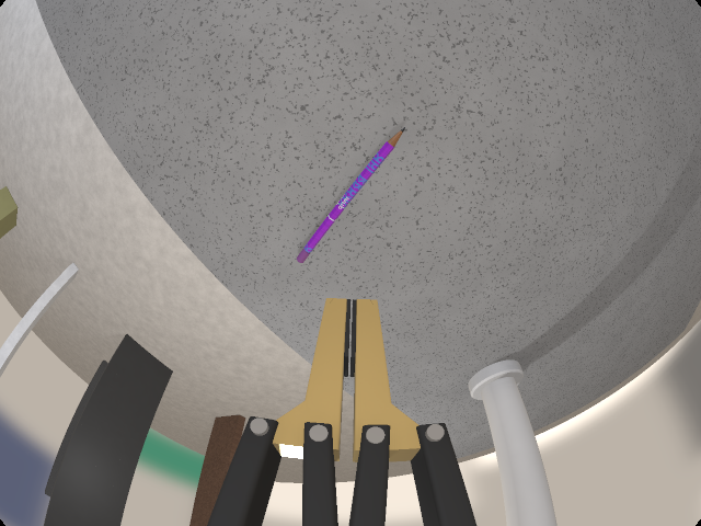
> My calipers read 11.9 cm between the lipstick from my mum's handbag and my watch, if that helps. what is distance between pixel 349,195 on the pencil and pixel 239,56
13.2 cm
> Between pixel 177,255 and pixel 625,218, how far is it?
131.6 cm
